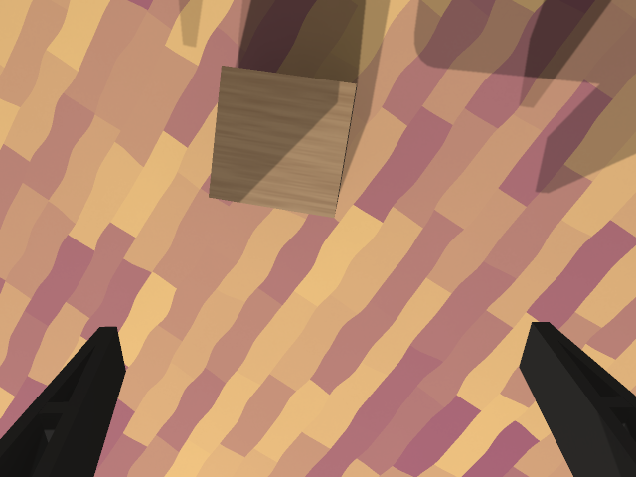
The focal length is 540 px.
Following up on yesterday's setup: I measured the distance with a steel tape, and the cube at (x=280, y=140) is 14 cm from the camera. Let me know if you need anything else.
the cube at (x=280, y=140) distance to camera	14 cm
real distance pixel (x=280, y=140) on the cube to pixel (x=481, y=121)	6.7 cm
